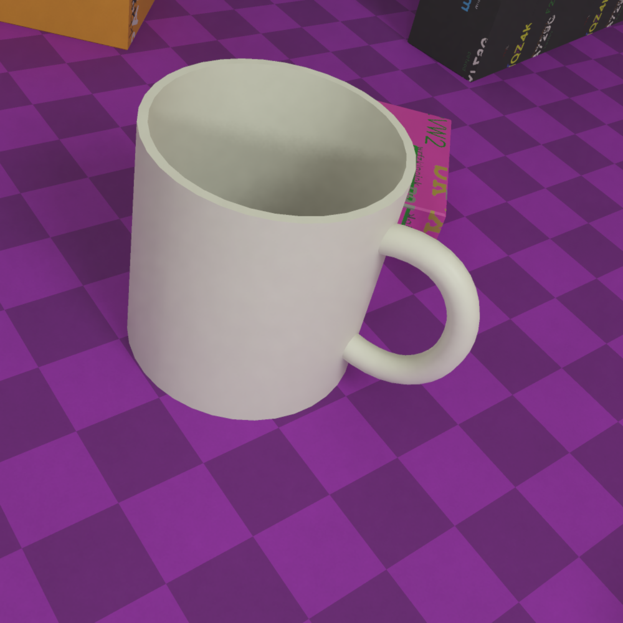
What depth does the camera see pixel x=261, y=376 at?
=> 255 millimeters
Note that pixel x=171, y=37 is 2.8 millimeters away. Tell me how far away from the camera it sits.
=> Roughly 441 millimeters. The 2.8 millimeters figure must have the wrong number or unit.
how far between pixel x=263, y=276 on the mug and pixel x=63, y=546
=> 96 millimeters
